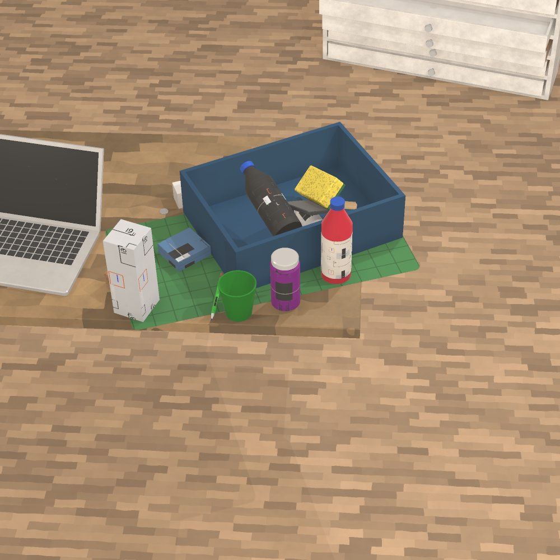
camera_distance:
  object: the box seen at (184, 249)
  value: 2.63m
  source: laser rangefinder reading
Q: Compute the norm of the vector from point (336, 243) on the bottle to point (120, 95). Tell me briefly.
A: Straight line: 2.16m.
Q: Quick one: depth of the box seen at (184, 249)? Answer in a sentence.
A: It's 2.63m away.
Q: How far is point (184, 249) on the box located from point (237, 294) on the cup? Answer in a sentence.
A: I get 0.18m.
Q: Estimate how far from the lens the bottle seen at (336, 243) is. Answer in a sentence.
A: It's 2.51m away.
